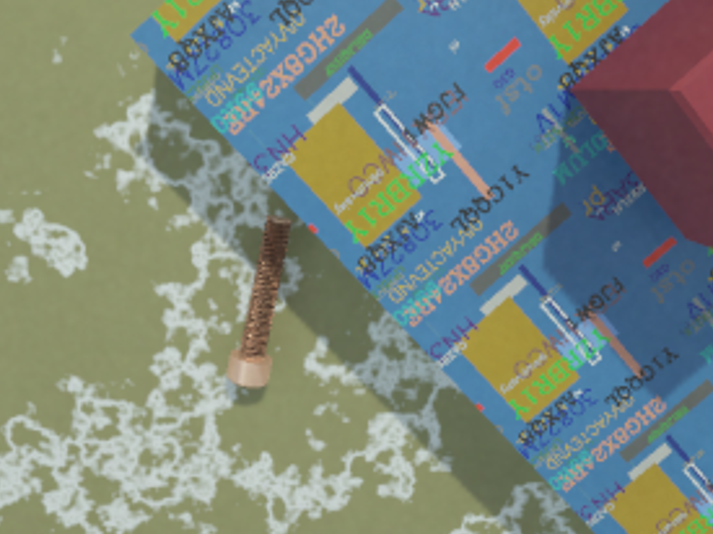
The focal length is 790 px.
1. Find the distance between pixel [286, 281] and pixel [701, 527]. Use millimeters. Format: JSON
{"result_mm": 138}
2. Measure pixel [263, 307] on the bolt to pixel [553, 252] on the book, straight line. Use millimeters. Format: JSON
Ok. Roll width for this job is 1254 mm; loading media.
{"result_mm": 80}
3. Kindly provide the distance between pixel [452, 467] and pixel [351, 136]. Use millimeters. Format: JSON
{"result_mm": 117}
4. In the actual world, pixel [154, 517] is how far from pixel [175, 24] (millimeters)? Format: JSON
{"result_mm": 148}
